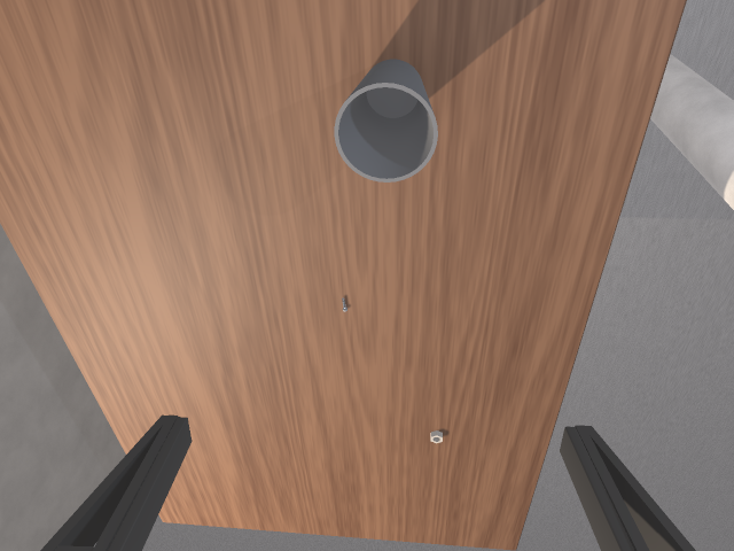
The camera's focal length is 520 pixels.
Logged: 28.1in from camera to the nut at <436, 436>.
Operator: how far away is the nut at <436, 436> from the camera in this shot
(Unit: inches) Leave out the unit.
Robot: 28.1
